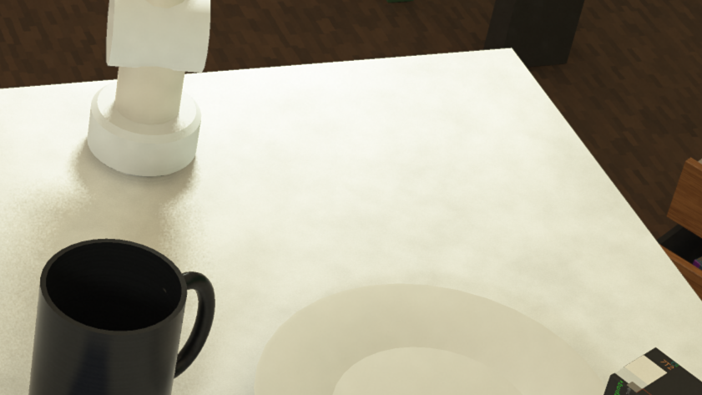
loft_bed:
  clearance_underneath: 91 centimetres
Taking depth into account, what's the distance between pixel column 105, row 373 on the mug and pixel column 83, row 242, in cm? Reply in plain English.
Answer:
7.9 cm
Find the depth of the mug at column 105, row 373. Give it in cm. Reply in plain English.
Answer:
About 102.8 cm from the camera.
